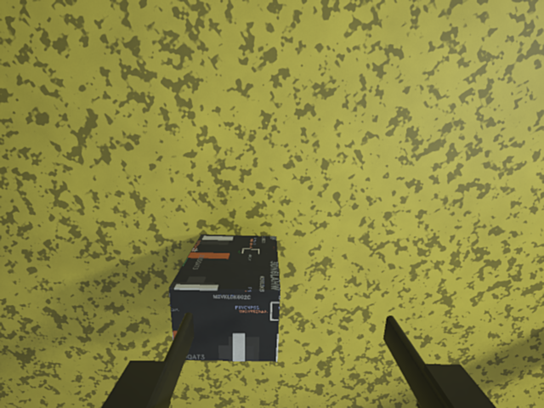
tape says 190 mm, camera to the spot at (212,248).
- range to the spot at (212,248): 190 mm
